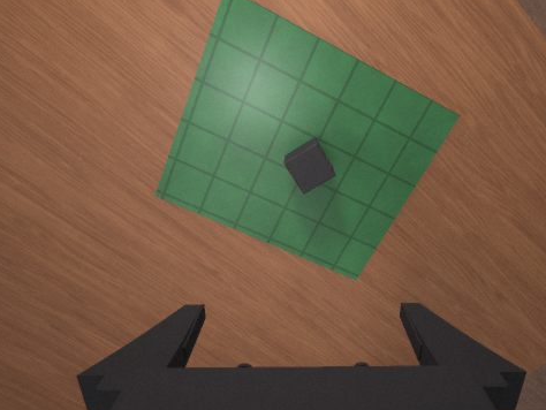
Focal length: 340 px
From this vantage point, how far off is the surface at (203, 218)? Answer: Approximately 50.4 cm
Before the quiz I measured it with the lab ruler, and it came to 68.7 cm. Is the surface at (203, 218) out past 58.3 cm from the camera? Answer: Yep
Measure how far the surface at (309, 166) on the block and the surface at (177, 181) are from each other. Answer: Approximately 25.4 cm
